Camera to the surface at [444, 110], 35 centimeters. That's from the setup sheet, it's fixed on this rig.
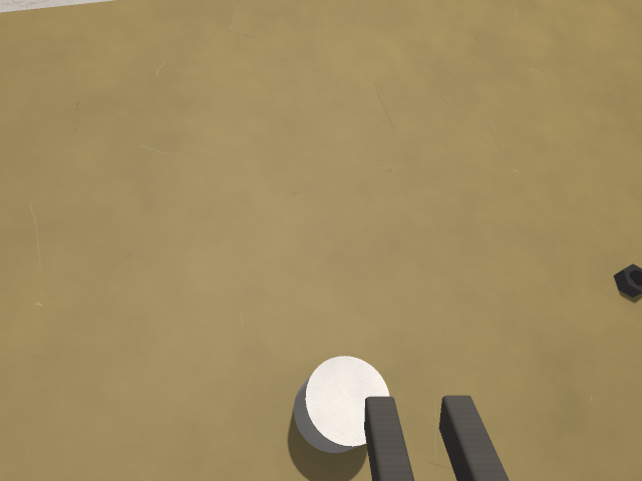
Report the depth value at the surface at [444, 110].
35 centimeters.
